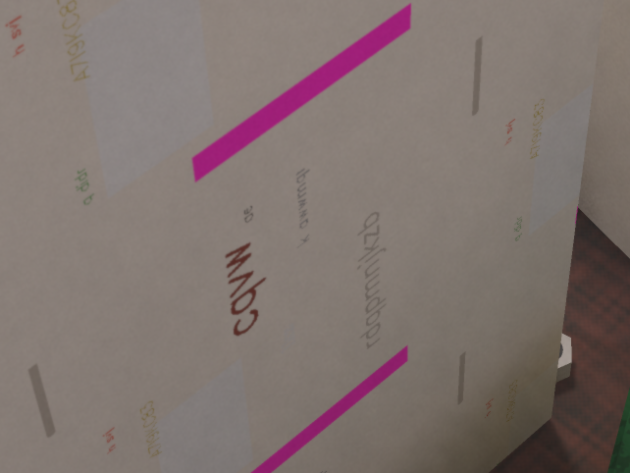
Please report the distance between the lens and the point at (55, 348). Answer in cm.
That's 21.1 centimetres.
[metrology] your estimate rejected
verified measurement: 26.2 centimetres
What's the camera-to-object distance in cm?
That's 26.2 centimetres.
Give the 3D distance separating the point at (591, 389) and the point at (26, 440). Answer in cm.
I get 19.4 centimetres.
